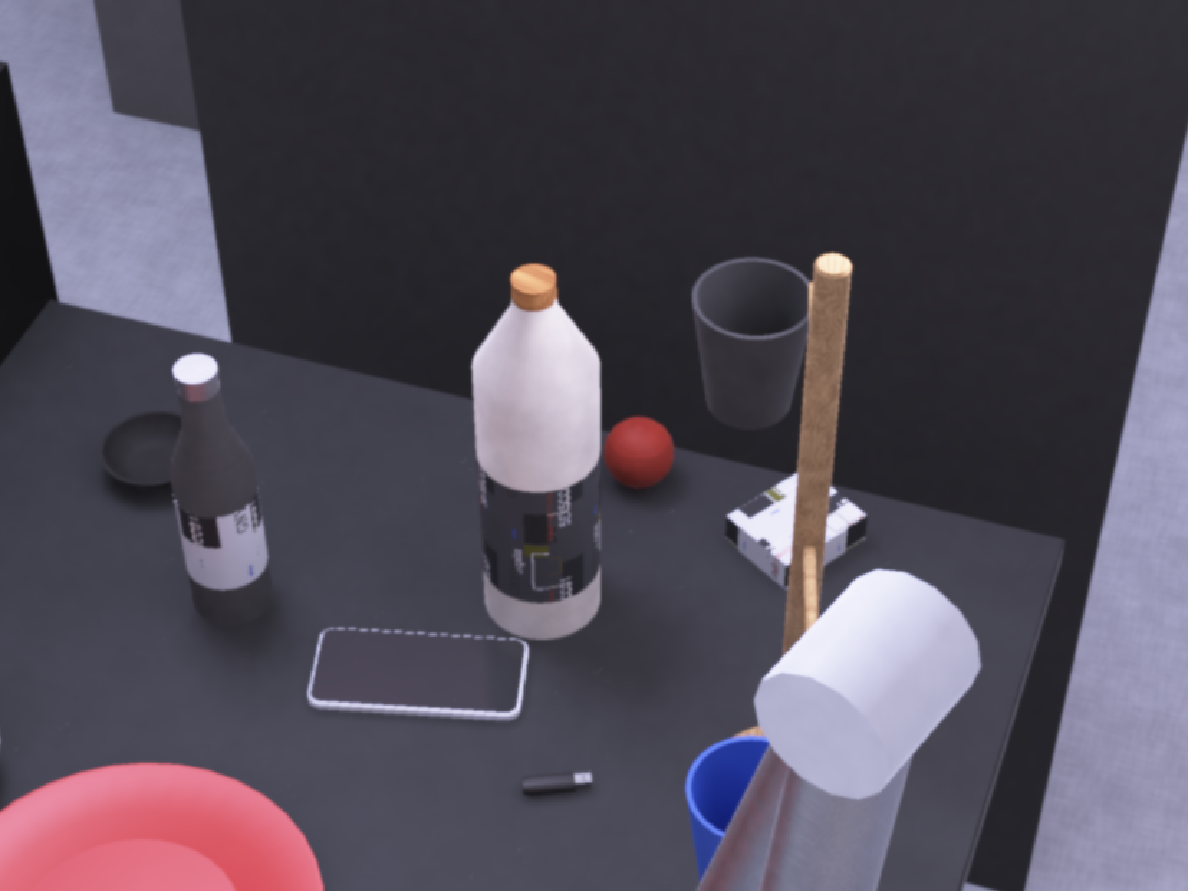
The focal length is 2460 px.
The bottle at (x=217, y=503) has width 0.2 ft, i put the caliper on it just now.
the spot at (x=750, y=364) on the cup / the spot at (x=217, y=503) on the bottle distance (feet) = 1.4
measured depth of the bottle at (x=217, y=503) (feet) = 6
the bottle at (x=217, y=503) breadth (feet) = 0.2
